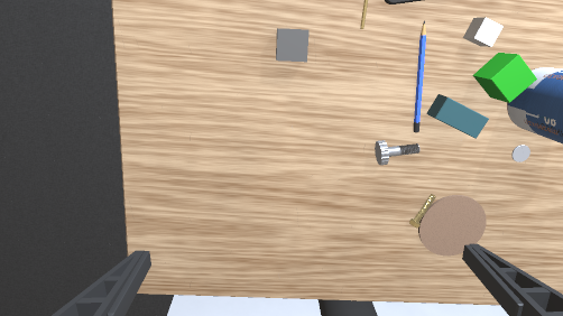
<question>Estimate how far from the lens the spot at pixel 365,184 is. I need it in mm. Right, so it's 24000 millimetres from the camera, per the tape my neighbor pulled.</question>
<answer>24000 millimetres can't be right. It looks like about 449 millimetres.</answer>
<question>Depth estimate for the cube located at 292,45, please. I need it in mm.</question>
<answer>359 millimetres.</answer>
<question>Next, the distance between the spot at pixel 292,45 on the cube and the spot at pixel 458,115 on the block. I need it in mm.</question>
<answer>202 millimetres.</answer>
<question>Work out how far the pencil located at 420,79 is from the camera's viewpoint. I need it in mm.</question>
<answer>400 millimetres.</answer>
